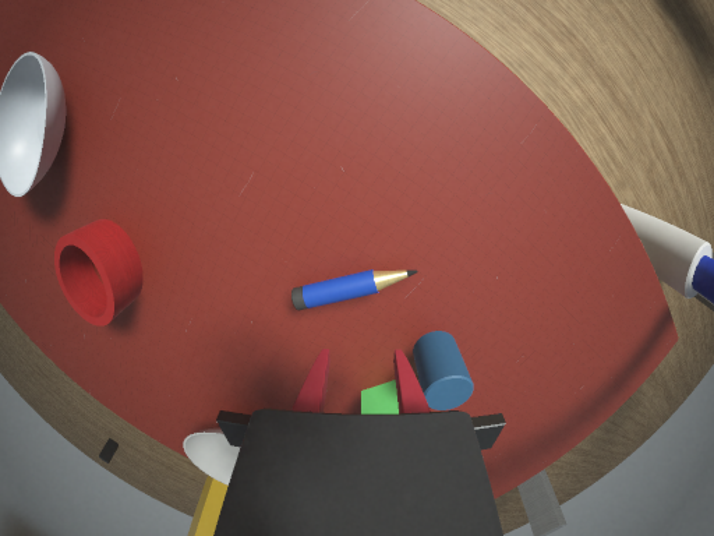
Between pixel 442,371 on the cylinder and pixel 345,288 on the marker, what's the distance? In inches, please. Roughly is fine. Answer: The distance from pixel 442,371 on the cylinder to pixel 345,288 on the marker is 4 inches.
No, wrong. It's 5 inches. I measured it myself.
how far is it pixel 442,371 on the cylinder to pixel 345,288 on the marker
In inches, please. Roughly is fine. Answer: The vector from pixel 442,371 on the cylinder to pixel 345,288 on the marker has a length of 5 inches.
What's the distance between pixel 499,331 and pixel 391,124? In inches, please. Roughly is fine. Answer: In the real scene, pixel 499,331 and pixel 391,124 are separated by 11 inches, point to point.
